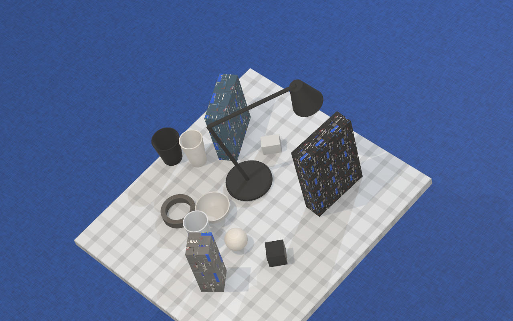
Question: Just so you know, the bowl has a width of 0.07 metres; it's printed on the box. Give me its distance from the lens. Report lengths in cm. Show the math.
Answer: Real size = 7.0 cm (as stated)
Edges: (202, 195), (225, 216)
Size in the image = sqrt((225 - 202)^2 + (216 - 195)^2) = 31 px
Focal length ≈ 1340 px
Depth = focal length * real size / size in the image = 1340 * 7.0 / 31 = 302.6 cm
